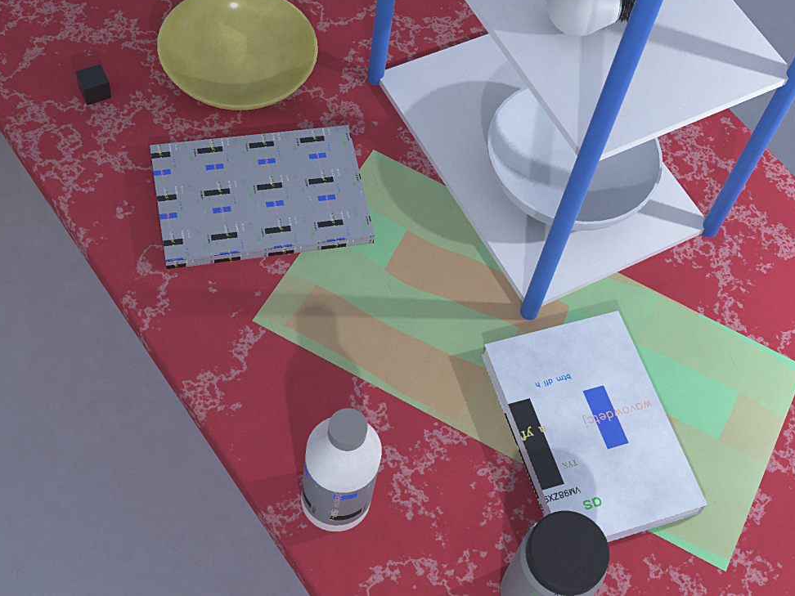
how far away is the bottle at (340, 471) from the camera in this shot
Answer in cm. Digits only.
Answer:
99.9
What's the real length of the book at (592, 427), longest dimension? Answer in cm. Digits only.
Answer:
20.5
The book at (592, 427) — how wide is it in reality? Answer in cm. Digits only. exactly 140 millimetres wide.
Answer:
14
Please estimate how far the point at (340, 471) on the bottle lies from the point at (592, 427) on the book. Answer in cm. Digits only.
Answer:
26.2
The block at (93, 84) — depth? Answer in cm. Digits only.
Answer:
126.4
